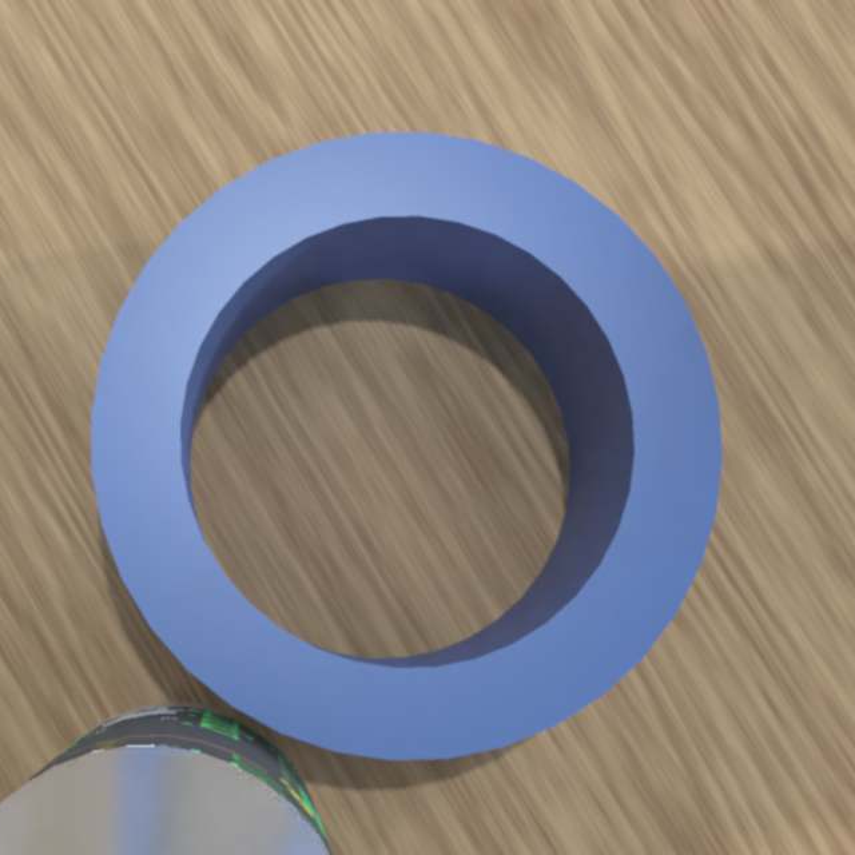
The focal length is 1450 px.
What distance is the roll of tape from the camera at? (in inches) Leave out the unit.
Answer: 10.2
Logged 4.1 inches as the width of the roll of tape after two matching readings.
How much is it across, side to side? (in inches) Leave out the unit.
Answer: 4.1
